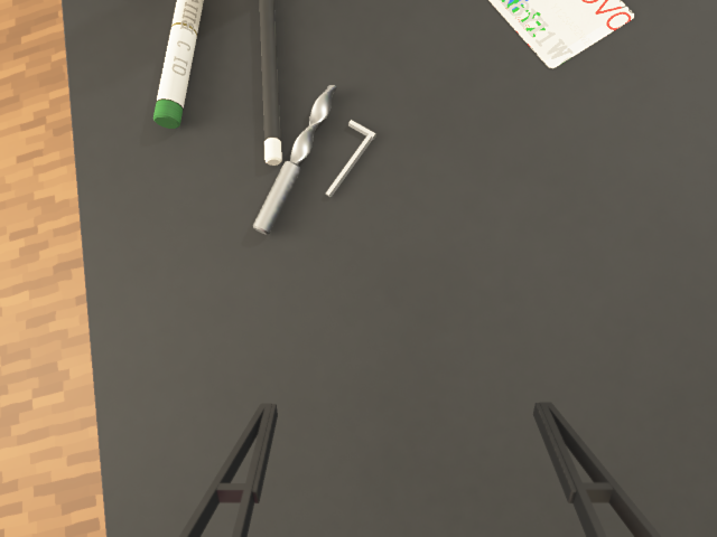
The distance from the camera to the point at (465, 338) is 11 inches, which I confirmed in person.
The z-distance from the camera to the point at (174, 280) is 12.4 inches.
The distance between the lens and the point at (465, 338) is 11 inches.
